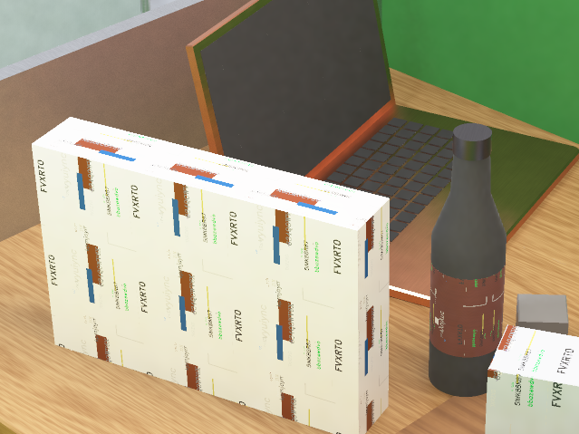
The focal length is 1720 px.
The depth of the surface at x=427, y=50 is 1.9 meters.
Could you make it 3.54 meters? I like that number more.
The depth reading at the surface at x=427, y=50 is 1.9 meters.
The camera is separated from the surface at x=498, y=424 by 1.29 meters.
